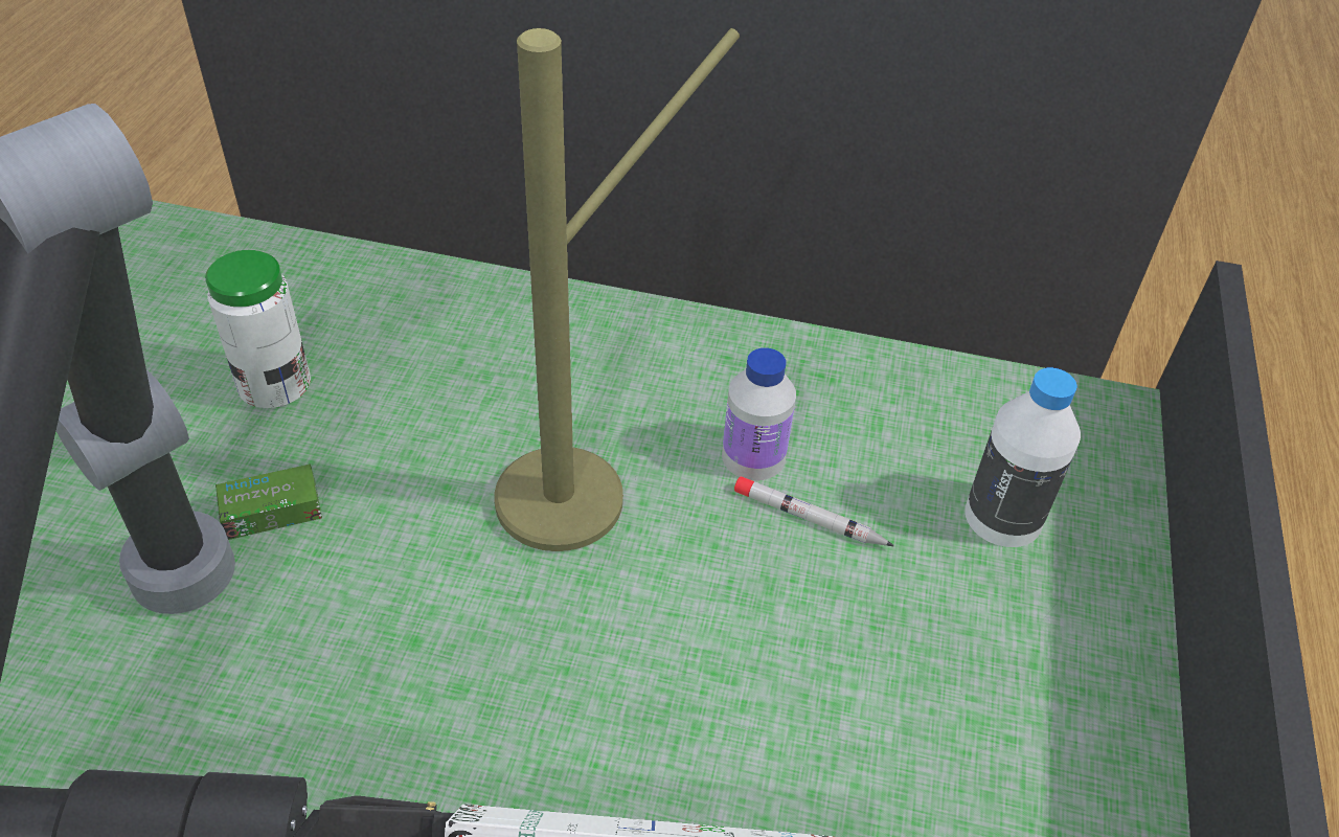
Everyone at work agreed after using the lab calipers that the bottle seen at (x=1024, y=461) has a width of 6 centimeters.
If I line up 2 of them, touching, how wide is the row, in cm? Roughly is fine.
12 centimeters
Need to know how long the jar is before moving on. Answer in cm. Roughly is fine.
~14 centimeters
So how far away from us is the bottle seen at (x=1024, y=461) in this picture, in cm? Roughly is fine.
~88 centimeters
